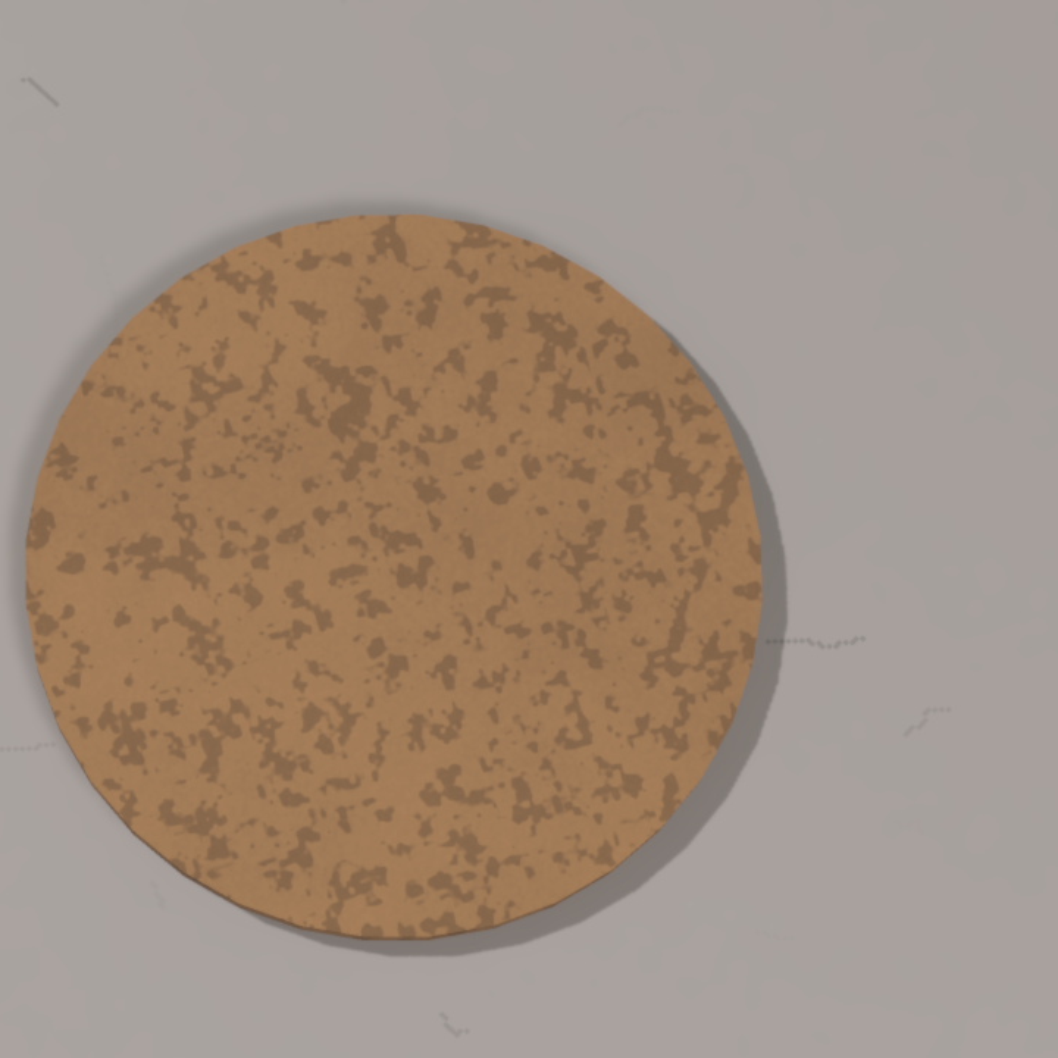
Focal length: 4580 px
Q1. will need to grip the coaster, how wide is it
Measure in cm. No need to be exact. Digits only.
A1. 9

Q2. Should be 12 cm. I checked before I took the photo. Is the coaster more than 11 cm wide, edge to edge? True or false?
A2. true

